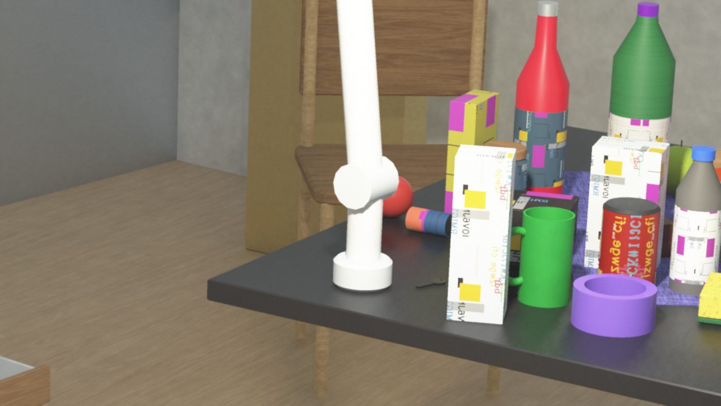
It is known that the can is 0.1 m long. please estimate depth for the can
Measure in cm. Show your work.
Physical span ≈ 10.0 cm (your figure)
Edges: (626, 275), (632, 197)
Apparent span = √((632 - 626)² + (275 - 197)²) = 78 px
Focal length ≈ 2210 px
Depth = focal length · physical span / apparent span = 2210 · 10.0 / 78 = 283.3 cm
